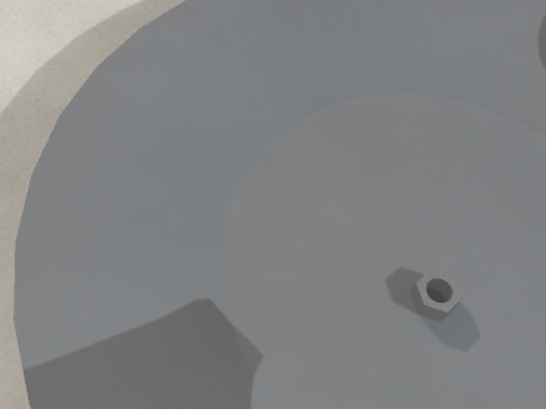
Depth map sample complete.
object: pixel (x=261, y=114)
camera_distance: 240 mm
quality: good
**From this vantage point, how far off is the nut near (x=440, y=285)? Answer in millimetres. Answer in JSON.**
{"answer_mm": 214}

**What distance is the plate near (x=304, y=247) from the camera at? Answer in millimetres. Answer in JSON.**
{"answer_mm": 219}

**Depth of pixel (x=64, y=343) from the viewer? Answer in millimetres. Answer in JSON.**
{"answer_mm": 180}

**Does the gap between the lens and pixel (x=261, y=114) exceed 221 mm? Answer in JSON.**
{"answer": true}

